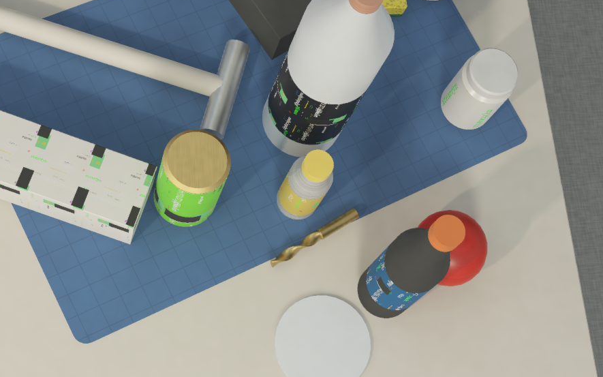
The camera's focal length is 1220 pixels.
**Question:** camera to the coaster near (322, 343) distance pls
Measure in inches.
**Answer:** 50.1 inches

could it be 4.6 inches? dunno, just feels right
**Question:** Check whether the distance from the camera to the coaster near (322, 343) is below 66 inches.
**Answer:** yes

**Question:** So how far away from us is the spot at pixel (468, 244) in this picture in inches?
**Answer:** 49.7 inches

